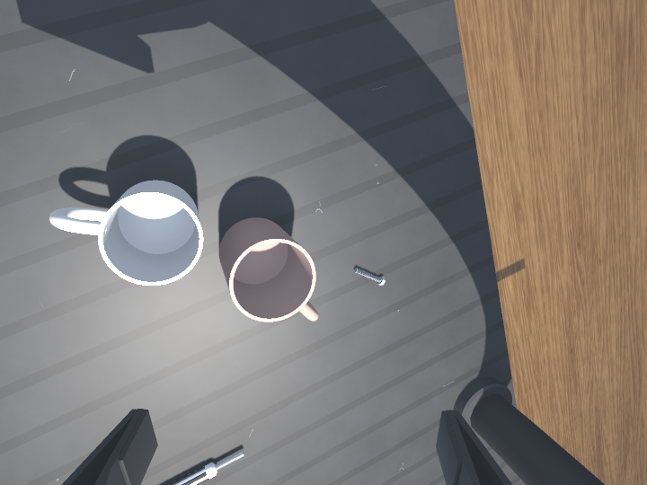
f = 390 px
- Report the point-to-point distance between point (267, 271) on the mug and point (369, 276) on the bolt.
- around 11.7 cm
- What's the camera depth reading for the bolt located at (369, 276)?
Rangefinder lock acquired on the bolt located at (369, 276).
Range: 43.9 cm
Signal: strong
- 43.9 cm
